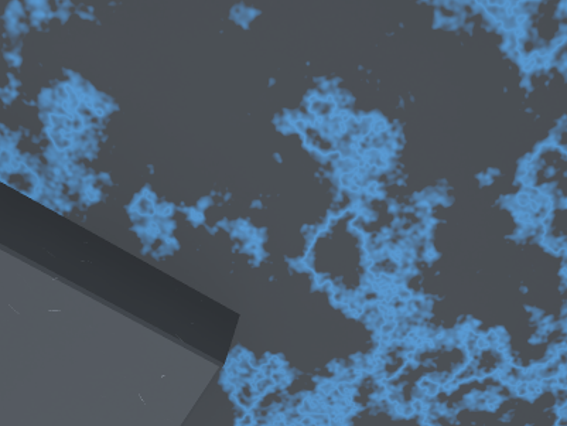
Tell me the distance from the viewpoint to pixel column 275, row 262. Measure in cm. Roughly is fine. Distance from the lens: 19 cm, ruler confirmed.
19
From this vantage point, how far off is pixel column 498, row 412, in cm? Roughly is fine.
20
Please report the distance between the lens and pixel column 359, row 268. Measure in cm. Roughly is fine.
19
